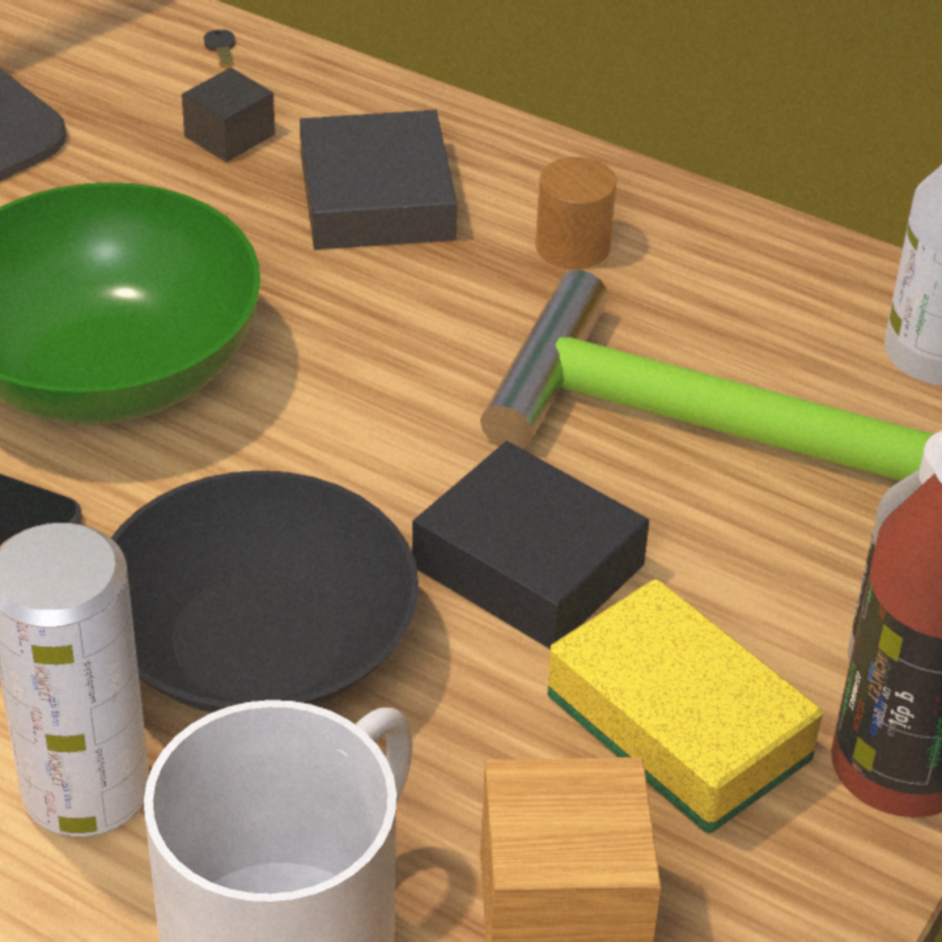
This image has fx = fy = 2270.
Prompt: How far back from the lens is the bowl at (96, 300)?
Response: 1157 millimeters

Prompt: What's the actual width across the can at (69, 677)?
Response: 51 millimeters

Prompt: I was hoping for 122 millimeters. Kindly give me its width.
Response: 51 millimeters

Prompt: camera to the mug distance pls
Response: 887 millimeters

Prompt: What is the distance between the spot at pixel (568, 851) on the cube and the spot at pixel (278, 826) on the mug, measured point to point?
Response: 119 millimeters

